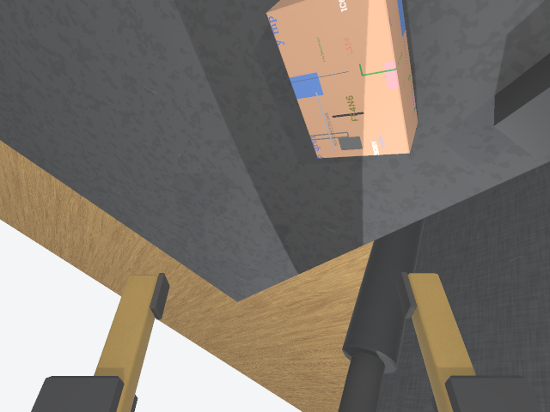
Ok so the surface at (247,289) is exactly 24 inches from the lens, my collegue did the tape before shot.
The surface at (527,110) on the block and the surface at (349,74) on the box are 4 inches apart.
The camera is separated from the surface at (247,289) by 24 inches.
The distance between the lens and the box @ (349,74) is 8.6 inches.
